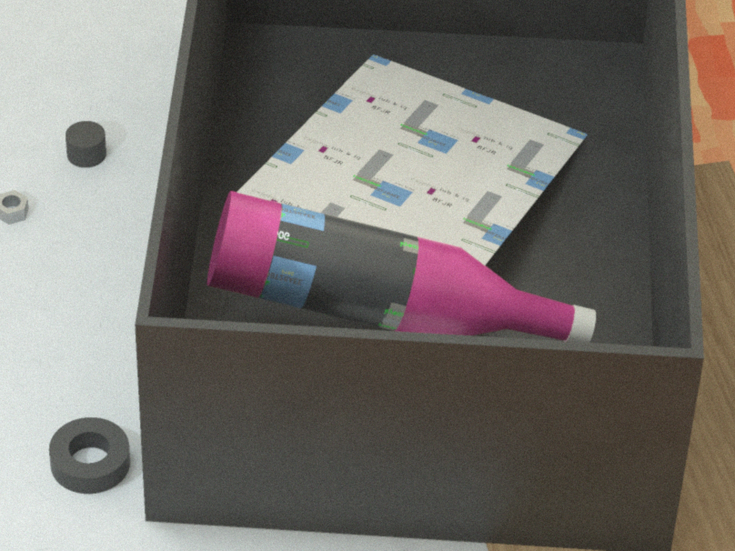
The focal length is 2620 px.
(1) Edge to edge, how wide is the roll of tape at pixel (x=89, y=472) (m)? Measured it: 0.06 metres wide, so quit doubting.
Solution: 0.06
